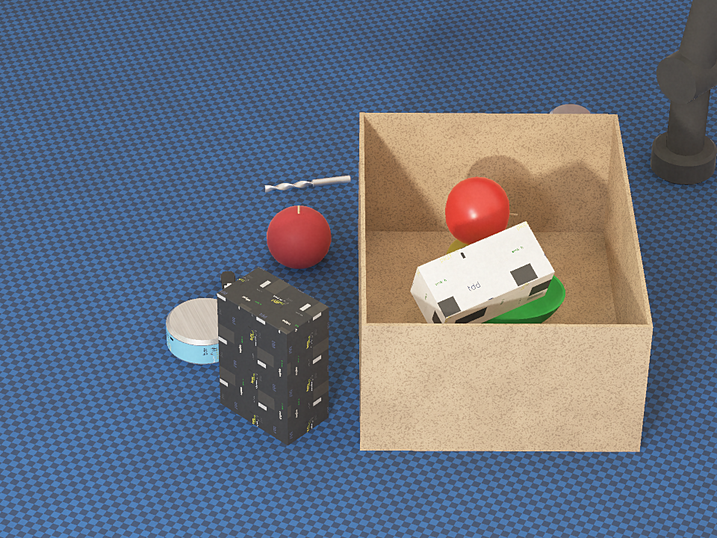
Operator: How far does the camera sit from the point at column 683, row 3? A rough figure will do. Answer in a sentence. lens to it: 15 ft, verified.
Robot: The camera is 15 ft from the point at column 683, row 3.
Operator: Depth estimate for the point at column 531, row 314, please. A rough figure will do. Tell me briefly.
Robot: 12 ft.
